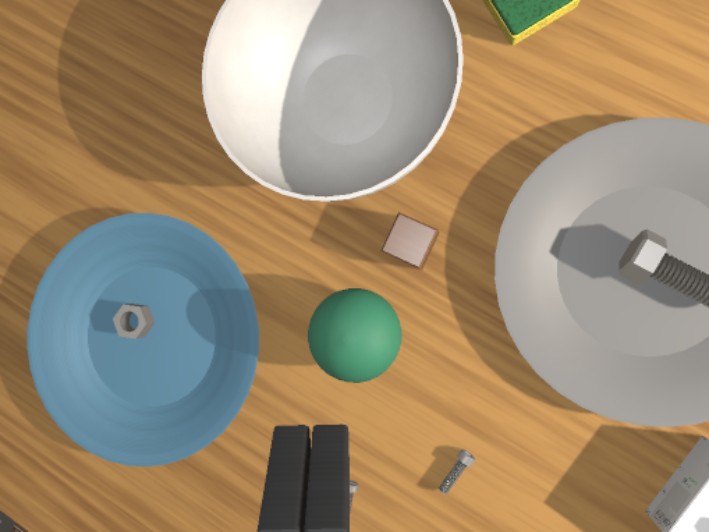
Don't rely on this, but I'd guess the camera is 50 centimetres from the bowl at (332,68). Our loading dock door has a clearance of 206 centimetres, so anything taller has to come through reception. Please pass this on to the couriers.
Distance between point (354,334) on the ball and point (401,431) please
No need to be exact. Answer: approximately 11 centimetres
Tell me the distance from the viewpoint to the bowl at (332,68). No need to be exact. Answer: approximately 45 centimetres
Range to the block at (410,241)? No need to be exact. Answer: approximately 41 centimetres
